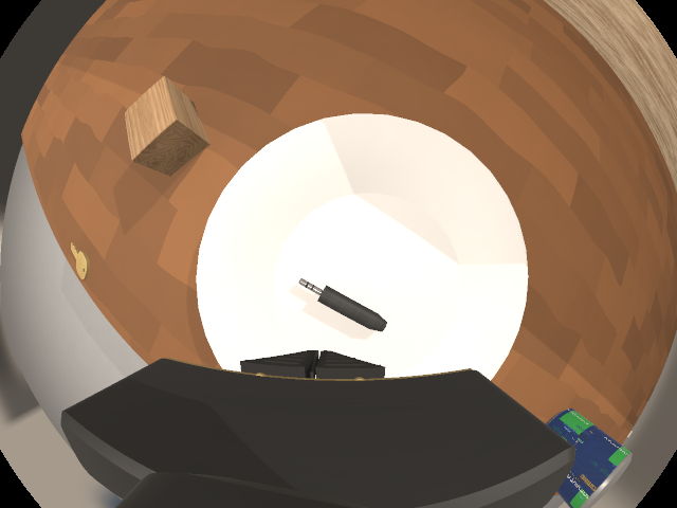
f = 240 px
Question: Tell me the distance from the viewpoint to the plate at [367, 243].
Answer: around 13.7 centimetres

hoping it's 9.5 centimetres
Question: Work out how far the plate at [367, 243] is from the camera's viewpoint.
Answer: around 13.7 centimetres

